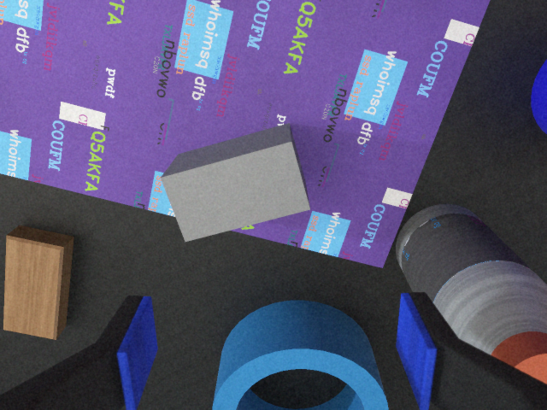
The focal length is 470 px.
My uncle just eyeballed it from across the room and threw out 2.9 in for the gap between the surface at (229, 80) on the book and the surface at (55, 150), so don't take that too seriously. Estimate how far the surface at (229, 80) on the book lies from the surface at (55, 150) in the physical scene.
roughly 4 in
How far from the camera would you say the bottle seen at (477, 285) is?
roughly 7.9 in
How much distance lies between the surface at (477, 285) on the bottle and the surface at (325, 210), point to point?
roughly 3.6 in
